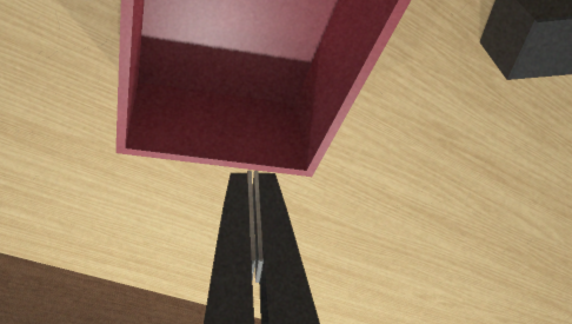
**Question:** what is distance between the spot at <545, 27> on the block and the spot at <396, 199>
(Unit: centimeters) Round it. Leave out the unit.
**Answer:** 22

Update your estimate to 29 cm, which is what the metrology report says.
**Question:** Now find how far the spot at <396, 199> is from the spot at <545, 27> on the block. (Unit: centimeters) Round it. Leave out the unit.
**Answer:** 29

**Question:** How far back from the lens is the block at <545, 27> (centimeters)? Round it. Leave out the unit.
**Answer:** 33

